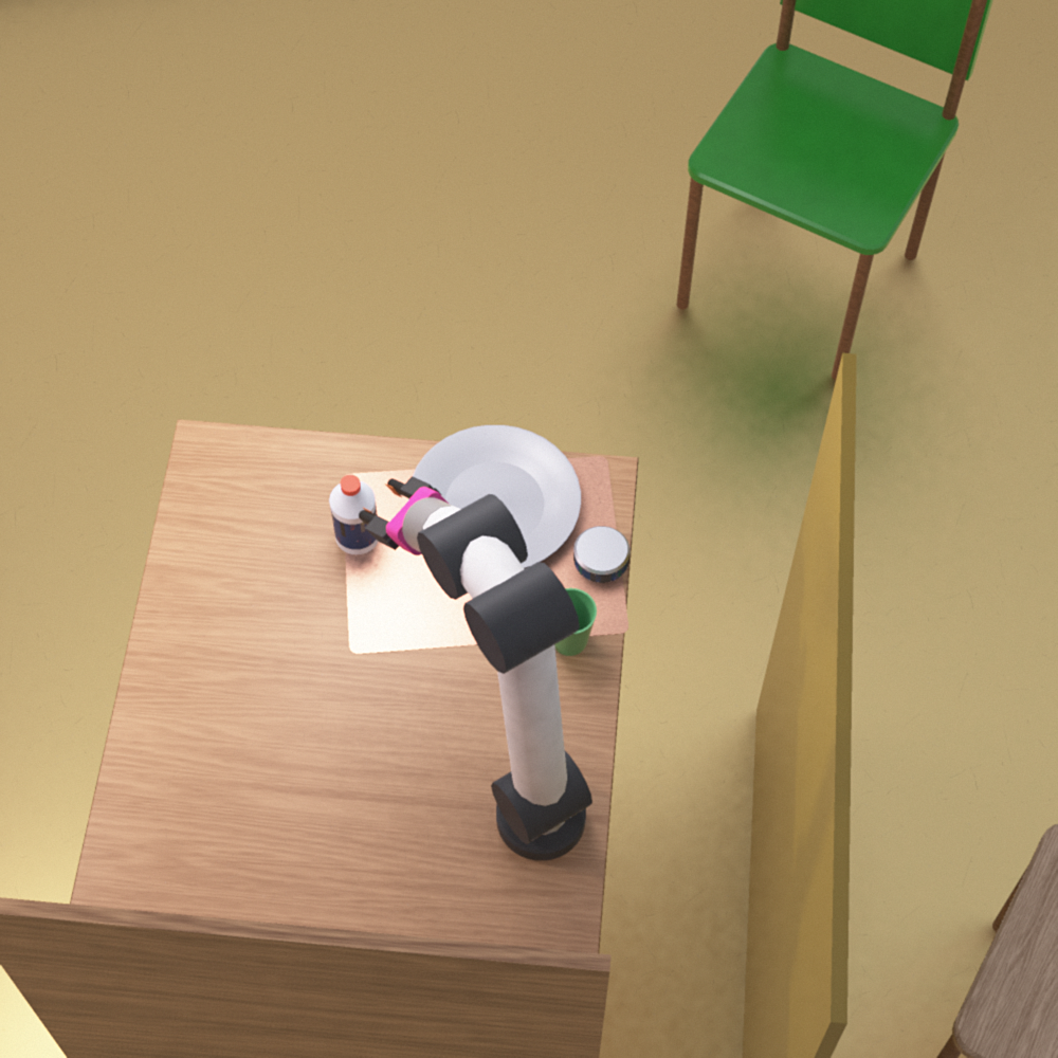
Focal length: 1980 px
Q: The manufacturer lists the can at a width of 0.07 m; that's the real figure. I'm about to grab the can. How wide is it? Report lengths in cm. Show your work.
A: True size ~ 7.0 cm (from the question)
So the width is 7.0 cm.
